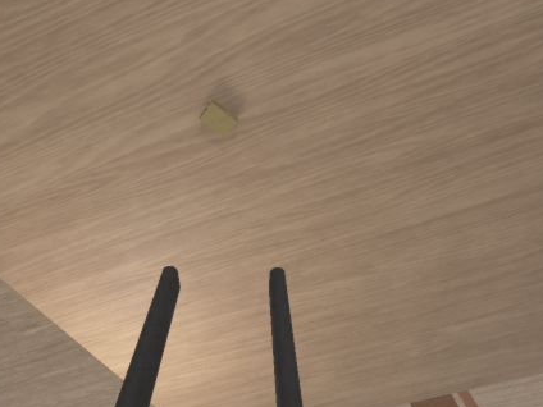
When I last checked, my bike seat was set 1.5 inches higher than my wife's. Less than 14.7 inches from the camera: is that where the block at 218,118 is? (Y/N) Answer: Y.
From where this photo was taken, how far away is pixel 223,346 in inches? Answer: Its depth is about 20.6 inches.
